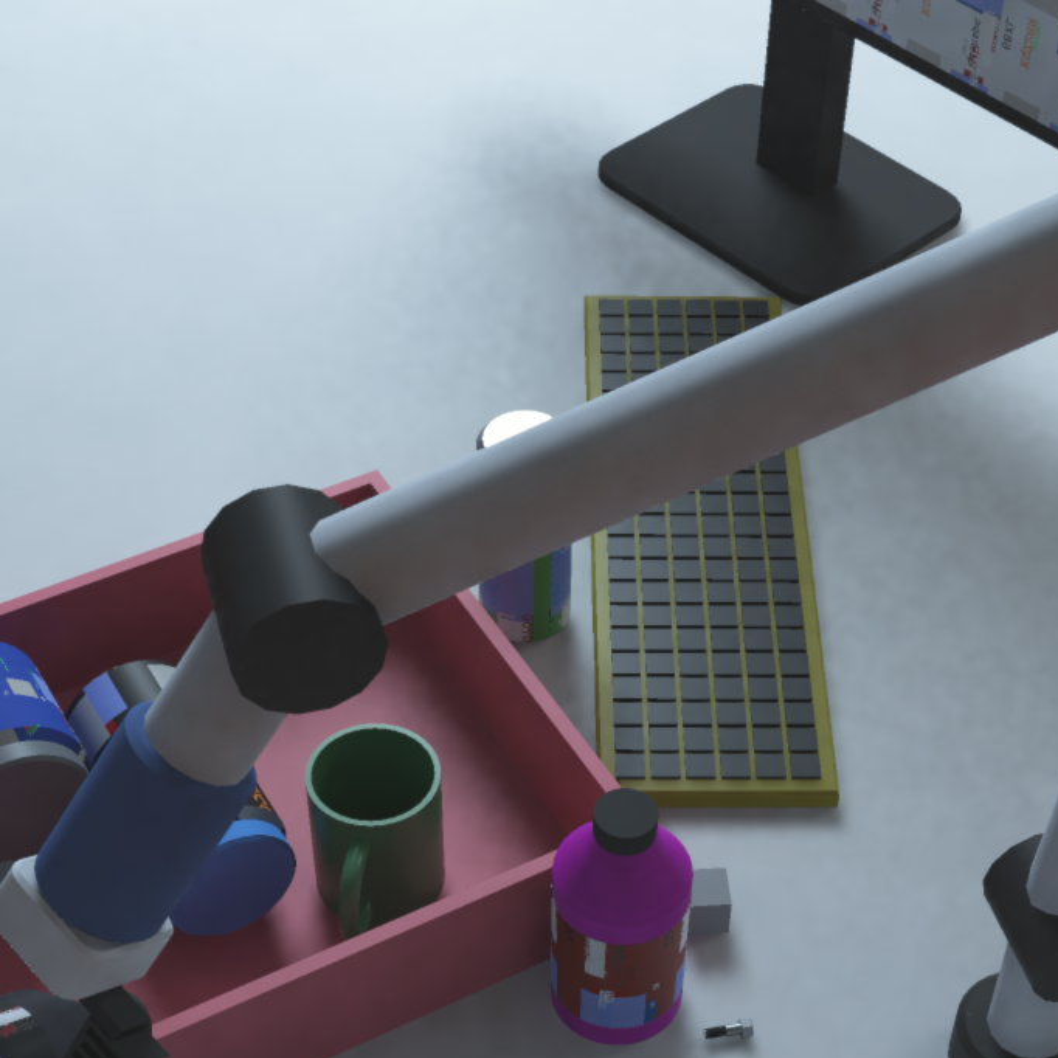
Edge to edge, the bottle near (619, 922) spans 0.065 metres.
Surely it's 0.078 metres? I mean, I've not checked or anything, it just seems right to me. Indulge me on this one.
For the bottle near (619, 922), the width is 0.065 metres.
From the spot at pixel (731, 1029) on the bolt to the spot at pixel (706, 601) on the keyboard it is 0.295 metres.
